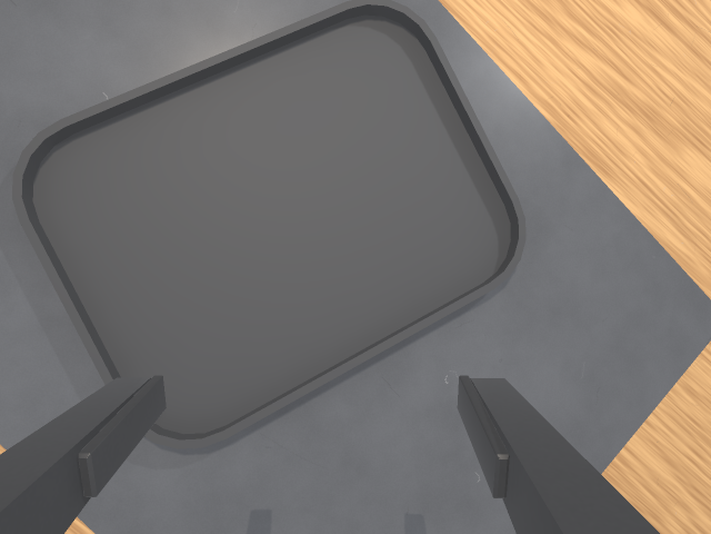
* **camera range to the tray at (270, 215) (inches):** 10.3
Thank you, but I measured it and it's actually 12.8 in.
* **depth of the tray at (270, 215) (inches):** 12.8
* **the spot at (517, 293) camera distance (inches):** 13.9
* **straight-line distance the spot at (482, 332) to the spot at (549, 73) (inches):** 8.5
